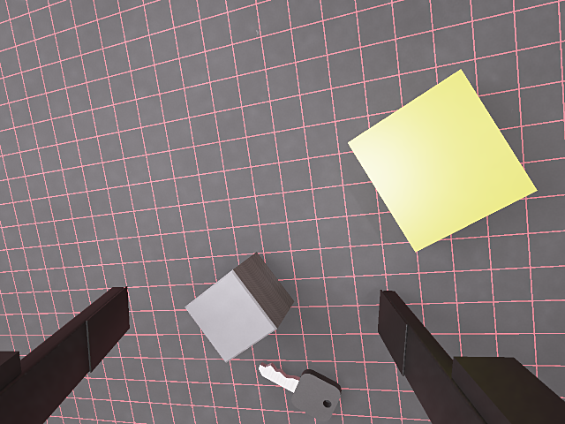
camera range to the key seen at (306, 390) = 6.7 inches
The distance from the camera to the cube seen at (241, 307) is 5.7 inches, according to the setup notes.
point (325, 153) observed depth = 6.1 inches
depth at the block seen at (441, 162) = 4.8 inches
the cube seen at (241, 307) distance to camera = 5.7 inches
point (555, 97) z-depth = 5.1 inches
